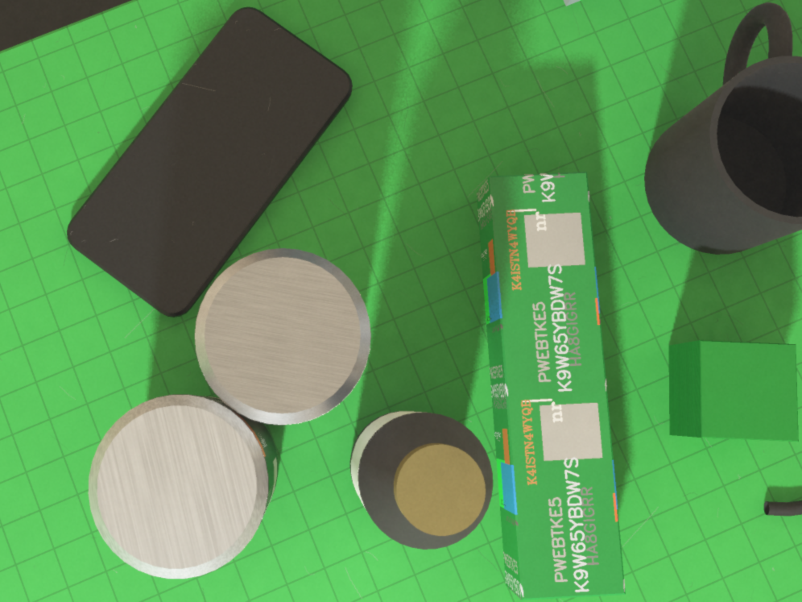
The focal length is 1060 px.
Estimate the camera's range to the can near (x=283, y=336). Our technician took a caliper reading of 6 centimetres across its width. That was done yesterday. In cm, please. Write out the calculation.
Physical size = 6.0 cm (given)
Edges: (220, 398), (344, 274)
Size in pixels = √((344 − 220)² + (398 − 274)²) = 175 px
Depth = focal length × physical size / size in pixels = 1060 × 6.0 / 175 = 36.3 cm
